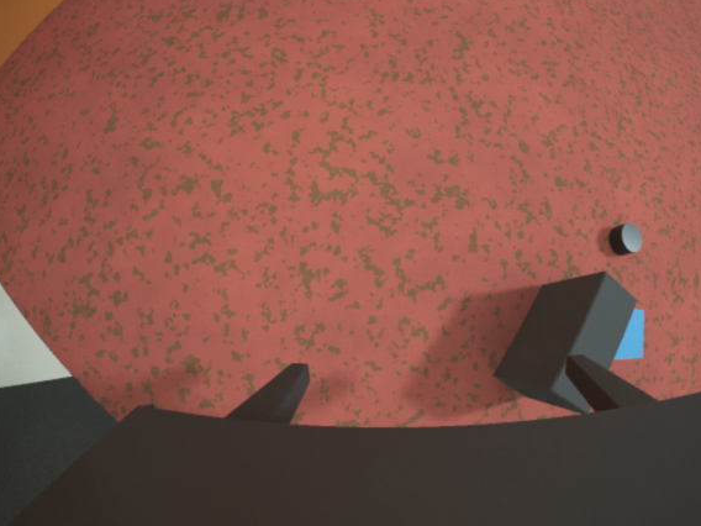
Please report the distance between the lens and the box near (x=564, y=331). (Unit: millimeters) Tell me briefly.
Around 151 mm.
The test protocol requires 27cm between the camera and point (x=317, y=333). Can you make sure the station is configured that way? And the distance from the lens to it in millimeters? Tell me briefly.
That's 191 mm.
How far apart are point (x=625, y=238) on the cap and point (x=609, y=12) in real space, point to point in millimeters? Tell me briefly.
Around 255 mm.
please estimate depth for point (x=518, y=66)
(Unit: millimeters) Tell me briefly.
Roughly 230 mm from the viewpoint.
